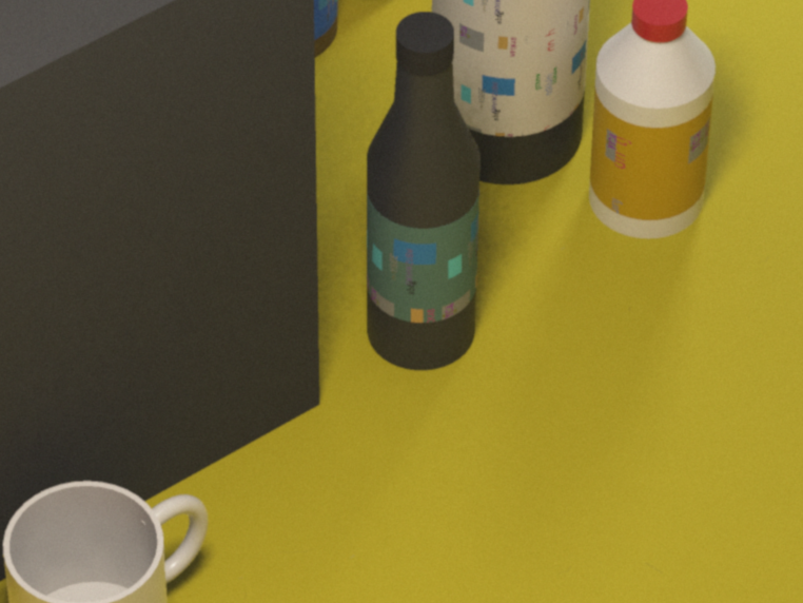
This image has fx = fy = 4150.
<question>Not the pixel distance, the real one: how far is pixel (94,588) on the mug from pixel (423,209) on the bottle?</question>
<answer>0.9 feet</answer>
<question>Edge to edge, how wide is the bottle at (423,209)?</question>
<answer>0.2 feet</answer>
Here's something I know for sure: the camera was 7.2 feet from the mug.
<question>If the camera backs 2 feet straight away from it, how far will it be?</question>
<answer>9.2 feet</answer>
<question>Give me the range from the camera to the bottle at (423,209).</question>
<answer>7.2 feet</answer>
